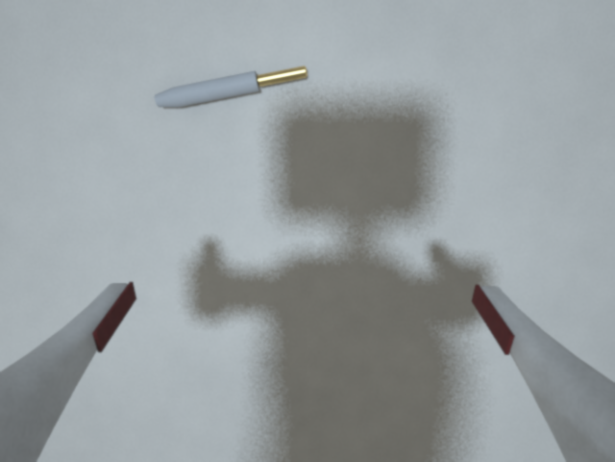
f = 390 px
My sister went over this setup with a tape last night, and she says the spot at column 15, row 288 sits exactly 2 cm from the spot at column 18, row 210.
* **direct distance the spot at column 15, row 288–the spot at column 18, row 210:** 2 cm
